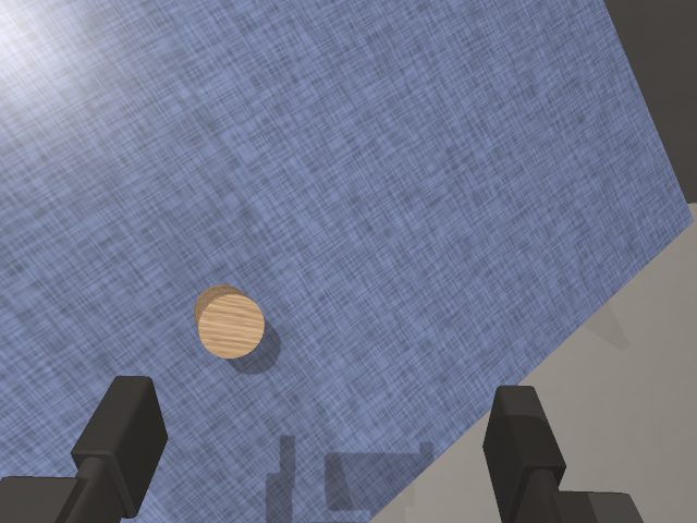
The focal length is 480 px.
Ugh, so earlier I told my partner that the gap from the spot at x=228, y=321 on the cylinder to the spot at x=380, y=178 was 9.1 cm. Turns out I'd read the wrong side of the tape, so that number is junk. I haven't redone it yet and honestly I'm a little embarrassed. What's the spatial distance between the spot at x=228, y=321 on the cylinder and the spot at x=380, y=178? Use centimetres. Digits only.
17.3
